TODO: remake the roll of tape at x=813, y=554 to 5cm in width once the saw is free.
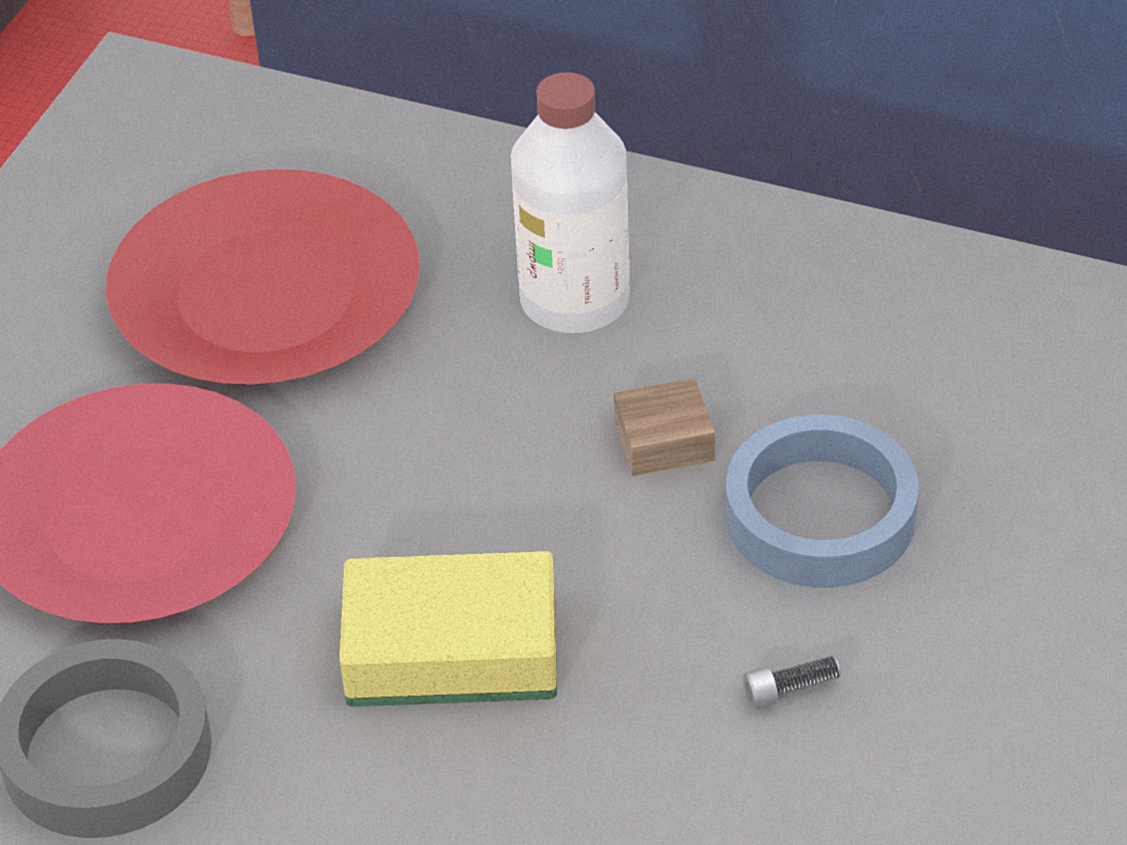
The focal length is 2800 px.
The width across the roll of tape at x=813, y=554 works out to 10cm.
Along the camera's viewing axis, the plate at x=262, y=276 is 156cm out.
